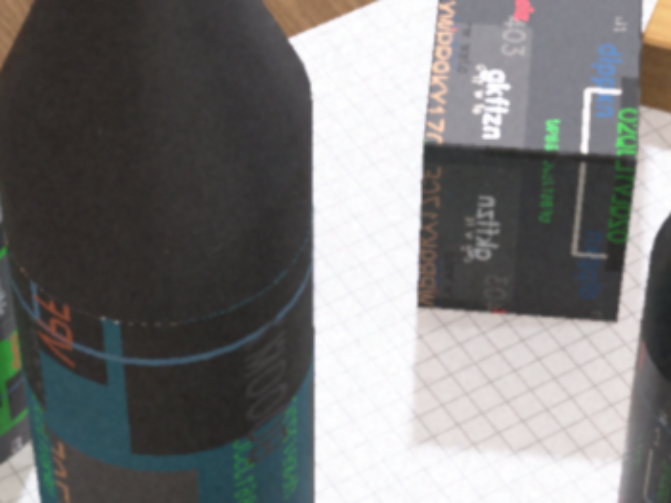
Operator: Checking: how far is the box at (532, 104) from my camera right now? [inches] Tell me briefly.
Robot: Close to 31.2 inches.
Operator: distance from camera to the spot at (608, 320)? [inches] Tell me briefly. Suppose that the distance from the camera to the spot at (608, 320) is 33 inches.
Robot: Using the given value, 33 inches.
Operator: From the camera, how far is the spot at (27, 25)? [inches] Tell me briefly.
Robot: The camera is 24.4 inches from the spot at (27, 25).
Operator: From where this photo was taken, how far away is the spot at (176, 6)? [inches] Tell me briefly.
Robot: It's 23.4 inches away.
